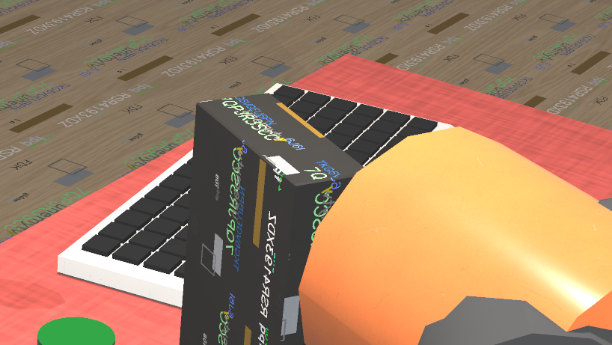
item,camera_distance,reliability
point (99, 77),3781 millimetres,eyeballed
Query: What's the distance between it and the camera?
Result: It's roughly 3214 millimetres from the lens.
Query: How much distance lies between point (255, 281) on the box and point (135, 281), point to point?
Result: My estimate is 221 millimetres.
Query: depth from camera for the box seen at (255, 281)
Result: 844 millimetres.
